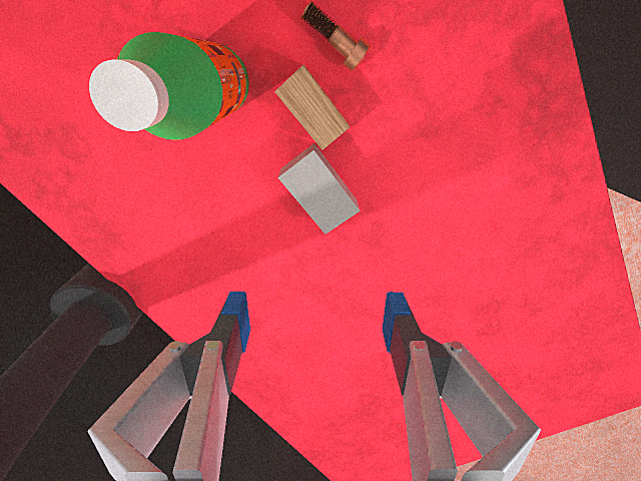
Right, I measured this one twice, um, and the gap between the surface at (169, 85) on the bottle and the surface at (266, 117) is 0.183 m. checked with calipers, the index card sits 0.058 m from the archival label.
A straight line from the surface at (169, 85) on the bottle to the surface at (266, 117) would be 0.183 m long.
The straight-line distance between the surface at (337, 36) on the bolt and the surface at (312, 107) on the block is 0.069 m.
